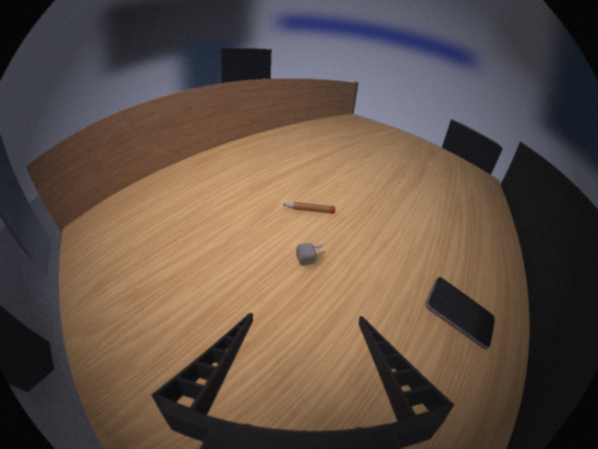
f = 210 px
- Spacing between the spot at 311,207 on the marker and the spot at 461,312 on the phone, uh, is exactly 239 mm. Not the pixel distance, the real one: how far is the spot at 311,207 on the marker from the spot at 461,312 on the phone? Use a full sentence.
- A straight line from the spot at 311,207 on the marker to the spot at 461,312 on the phone would be 239 mm long.
